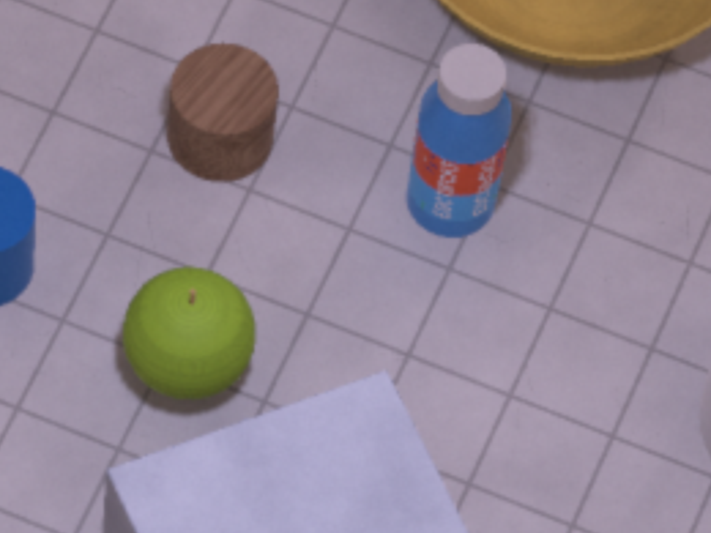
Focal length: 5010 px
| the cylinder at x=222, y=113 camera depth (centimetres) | 231 |
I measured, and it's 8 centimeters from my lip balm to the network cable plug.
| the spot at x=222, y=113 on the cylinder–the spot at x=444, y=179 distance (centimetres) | 11 |
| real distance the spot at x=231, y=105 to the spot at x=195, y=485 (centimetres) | 23 |
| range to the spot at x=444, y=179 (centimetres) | 230 |
